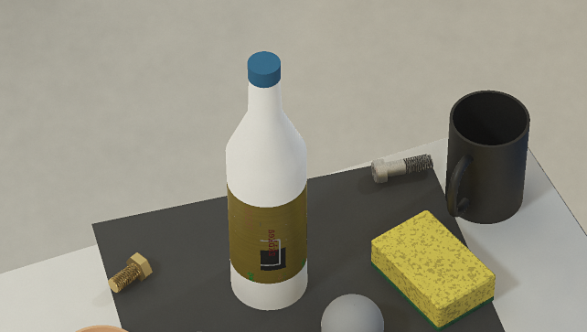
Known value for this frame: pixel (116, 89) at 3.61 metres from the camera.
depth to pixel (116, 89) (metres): 3.61
